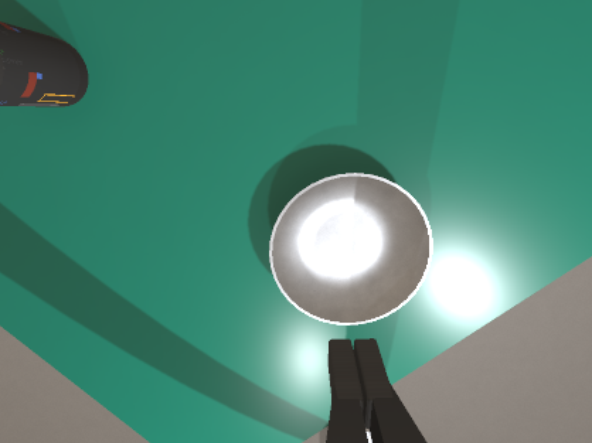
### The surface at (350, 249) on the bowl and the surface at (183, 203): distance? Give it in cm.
About 19.4 cm.

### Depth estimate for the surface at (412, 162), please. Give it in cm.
About 38.8 cm.

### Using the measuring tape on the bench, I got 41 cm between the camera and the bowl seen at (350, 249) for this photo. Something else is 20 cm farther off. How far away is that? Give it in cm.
61 cm.

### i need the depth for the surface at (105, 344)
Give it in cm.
About 45.6 cm.

